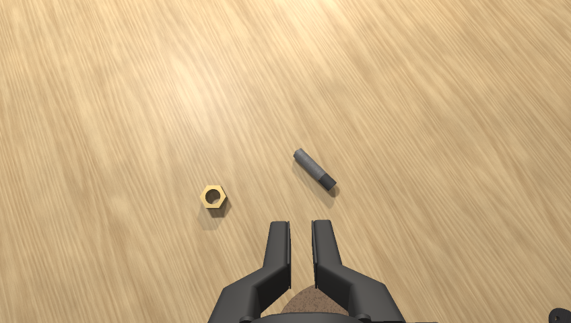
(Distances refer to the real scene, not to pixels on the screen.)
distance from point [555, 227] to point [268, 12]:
331mm.
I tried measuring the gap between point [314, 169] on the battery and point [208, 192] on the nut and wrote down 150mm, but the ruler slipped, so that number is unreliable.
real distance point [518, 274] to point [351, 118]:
188mm.
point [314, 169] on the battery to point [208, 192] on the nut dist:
93mm.
